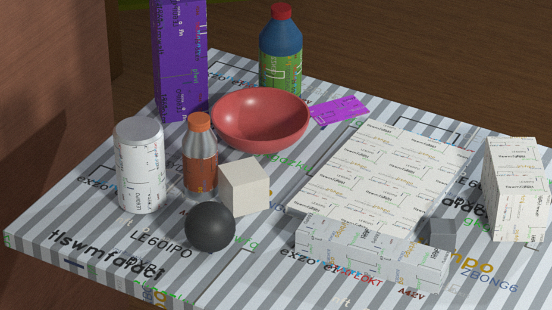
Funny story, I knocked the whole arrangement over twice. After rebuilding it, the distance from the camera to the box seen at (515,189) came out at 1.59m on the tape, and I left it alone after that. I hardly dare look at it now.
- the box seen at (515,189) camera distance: 1.59m.
